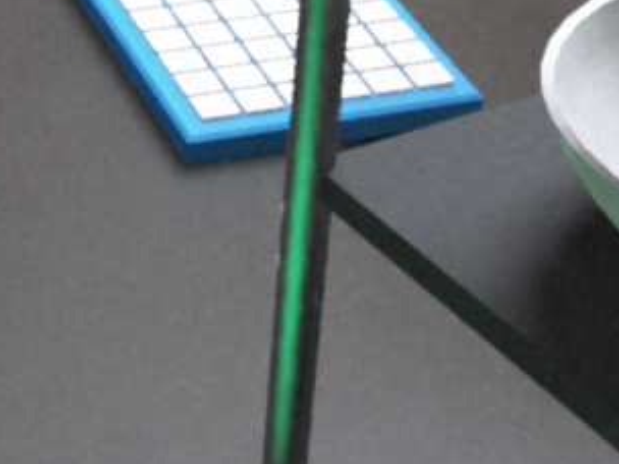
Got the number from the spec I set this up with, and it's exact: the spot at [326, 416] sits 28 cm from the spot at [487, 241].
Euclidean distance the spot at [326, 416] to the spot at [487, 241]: 28 cm
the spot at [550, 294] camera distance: 76 cm
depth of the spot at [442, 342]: 110 cm
